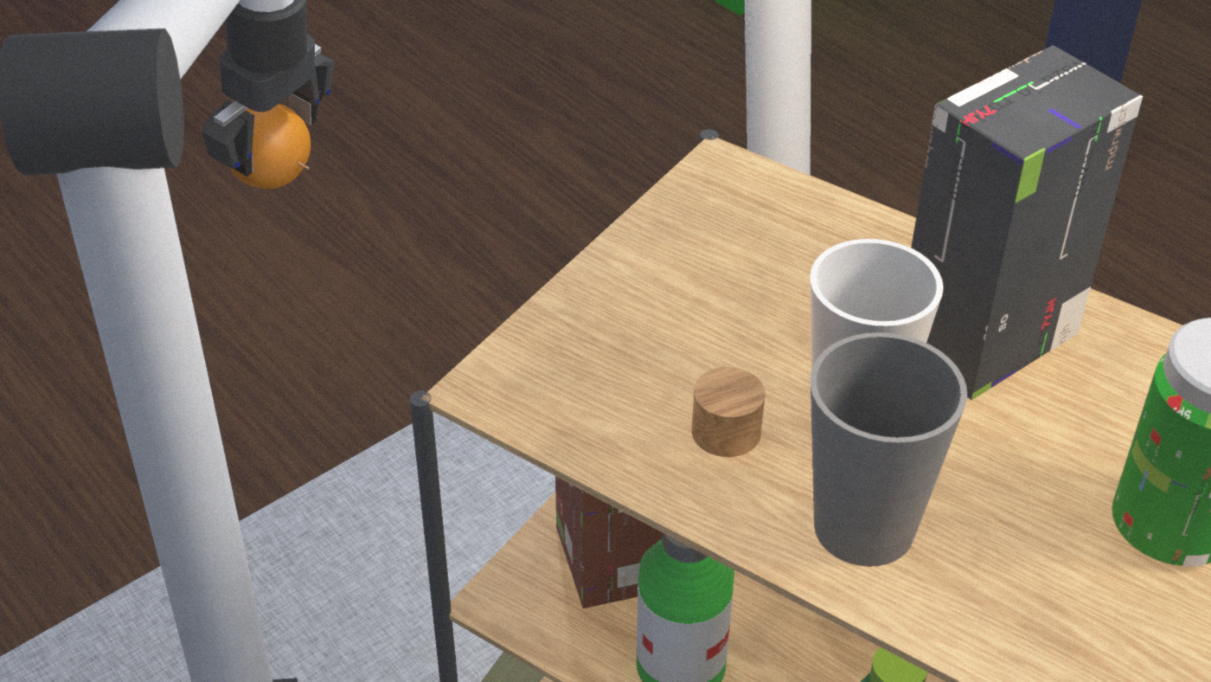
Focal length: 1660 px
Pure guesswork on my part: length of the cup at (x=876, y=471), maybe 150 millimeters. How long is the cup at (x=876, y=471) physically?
around 118 millimeters
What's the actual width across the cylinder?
37 millimeters, roughly.
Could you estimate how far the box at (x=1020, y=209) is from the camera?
The camera is 845 millimeters from the box at (x=1020, y=209).
